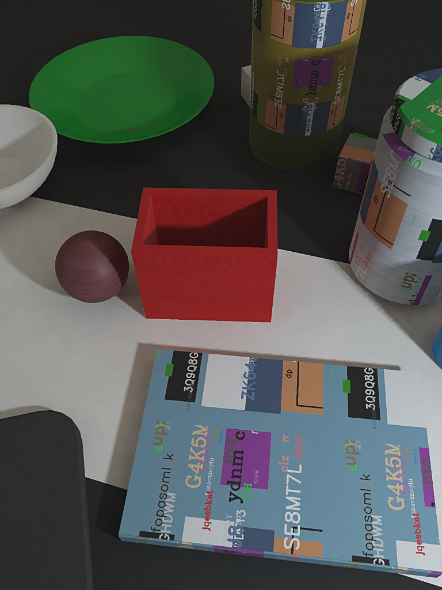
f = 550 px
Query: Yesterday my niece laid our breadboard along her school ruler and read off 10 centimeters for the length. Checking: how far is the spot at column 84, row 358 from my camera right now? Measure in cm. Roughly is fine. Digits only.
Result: 40
